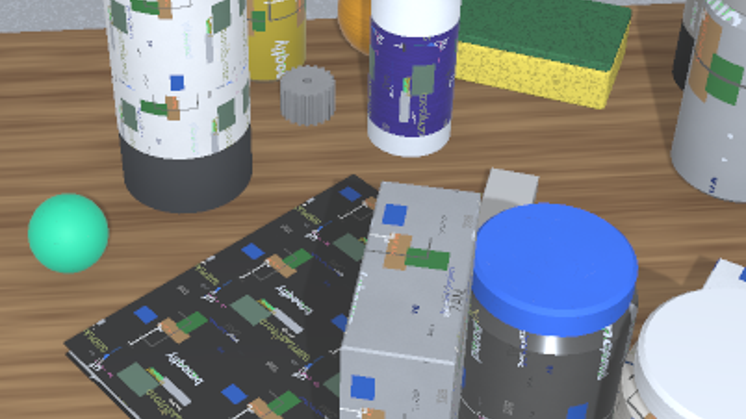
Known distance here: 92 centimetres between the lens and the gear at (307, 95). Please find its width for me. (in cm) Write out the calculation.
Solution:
Distance ≈ 92.0 cm (as stated)
Edges: (281, 95), (333, 95)
Apparent span = 333 − 281 = 52 px
Focal length ≈ 1370 px
Physical span = distance × apparent span / focal length = 92.0 × 52 / 1370 = 3.5 cm
